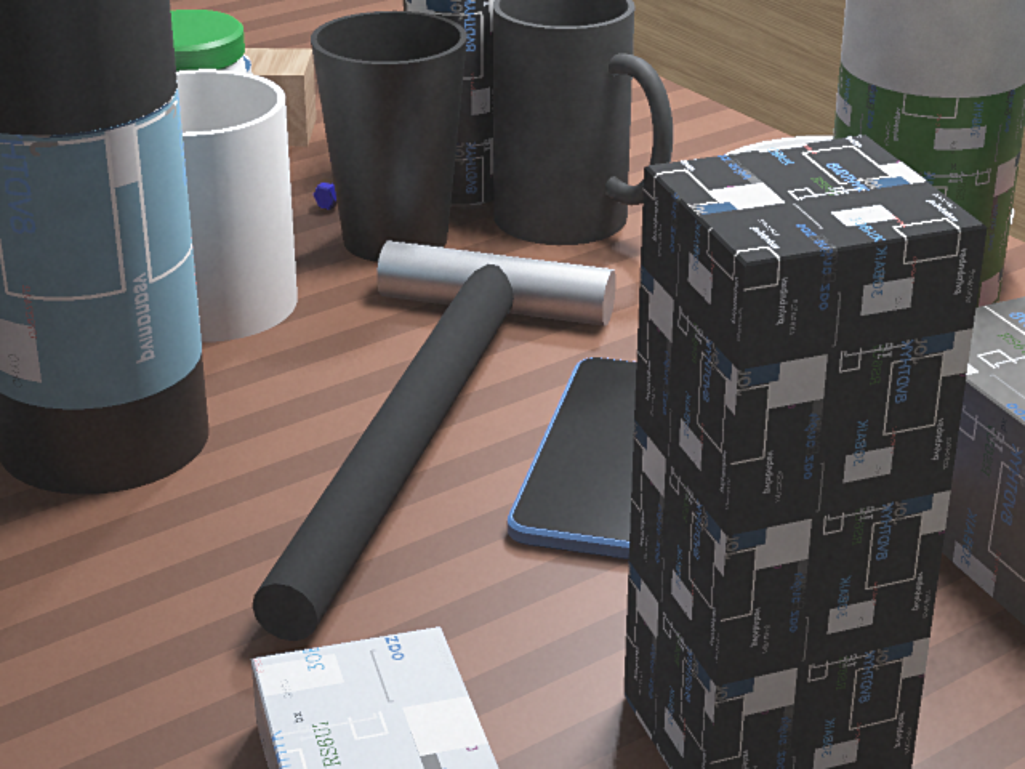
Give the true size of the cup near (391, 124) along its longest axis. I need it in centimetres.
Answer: 11.8 centimetres
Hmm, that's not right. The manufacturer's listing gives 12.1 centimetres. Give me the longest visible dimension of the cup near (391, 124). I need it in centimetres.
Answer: 12.1 centimetres
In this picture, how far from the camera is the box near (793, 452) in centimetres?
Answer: 55 centimetres
